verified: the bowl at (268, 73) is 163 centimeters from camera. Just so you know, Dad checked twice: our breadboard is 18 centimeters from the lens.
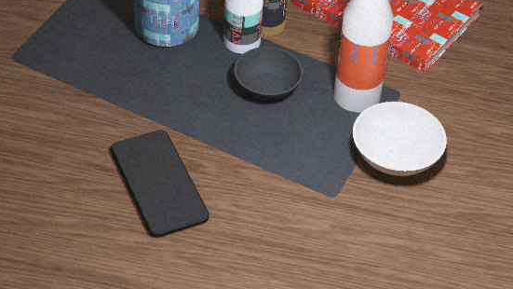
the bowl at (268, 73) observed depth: 163 centimeters
